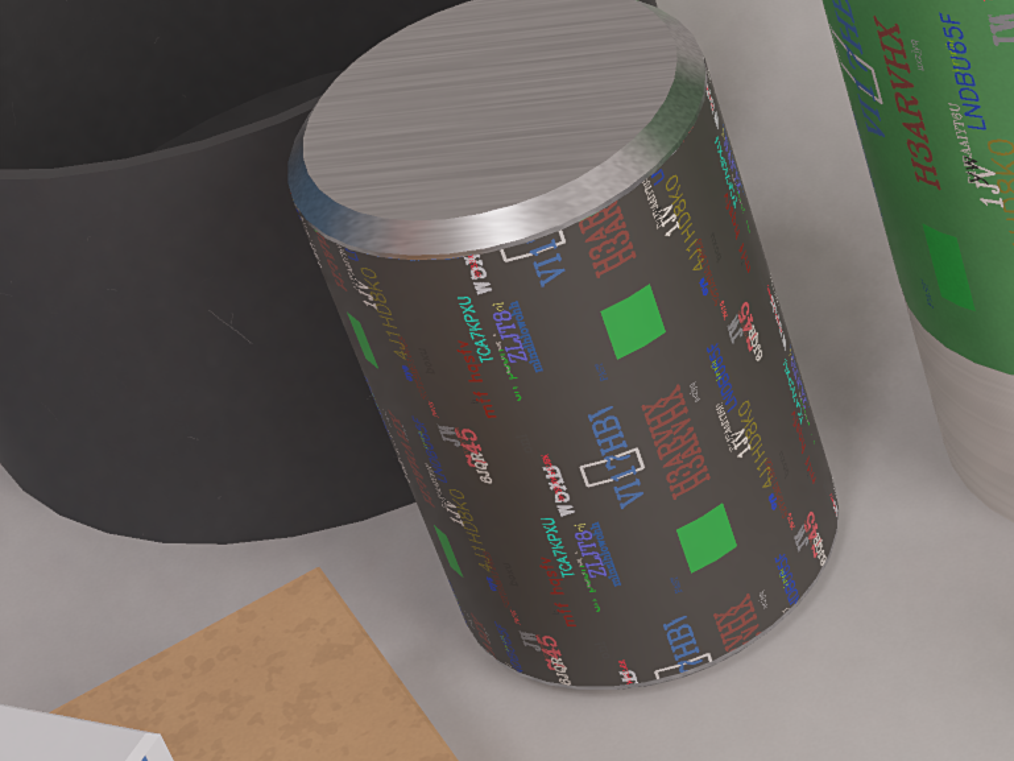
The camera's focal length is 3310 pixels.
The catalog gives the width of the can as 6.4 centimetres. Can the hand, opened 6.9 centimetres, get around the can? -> yes
